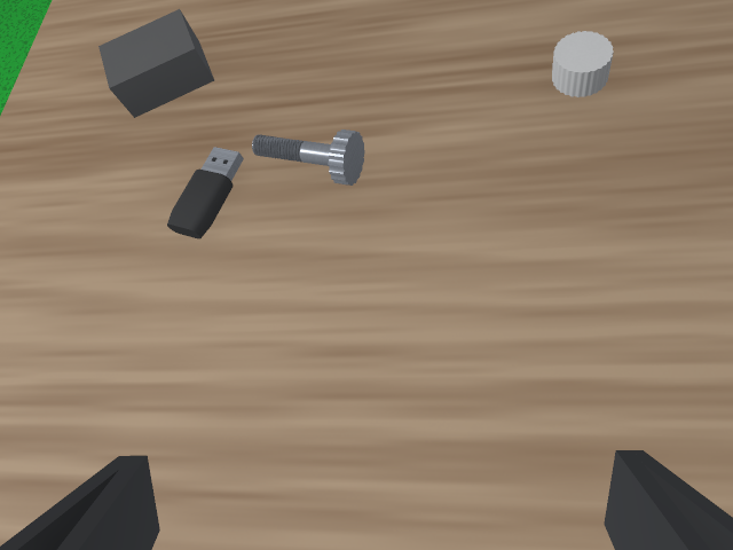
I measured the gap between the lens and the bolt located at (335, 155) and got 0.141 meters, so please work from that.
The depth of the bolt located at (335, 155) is 0.141 meters.
